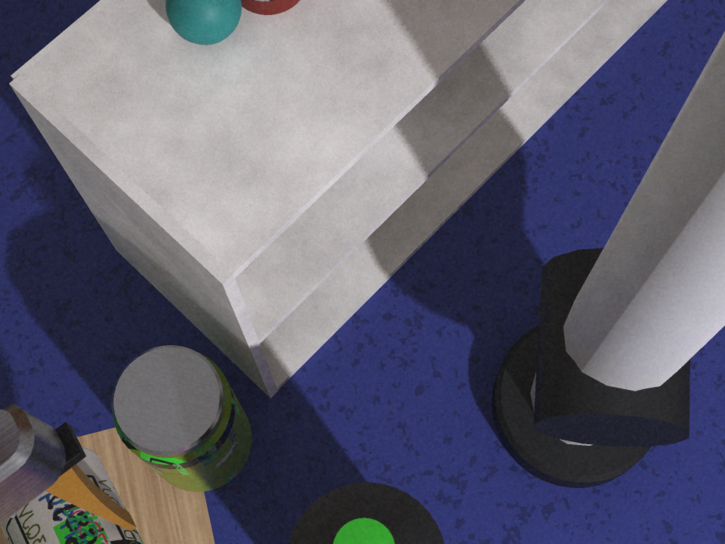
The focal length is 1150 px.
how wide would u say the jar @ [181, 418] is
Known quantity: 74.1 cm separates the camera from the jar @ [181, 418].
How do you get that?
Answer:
Distance from the camera ≈ 74.1 cm (as stated)
Opposite edges: (142, 459), (224, 376)
Apparent size = sqrt((224 - 142)^2 + (459 - 376)^2) = 117 px
Physical size = distance from the camera * apparent size / focal length = 74.1 * 117 / 1150 = 7.5 cm
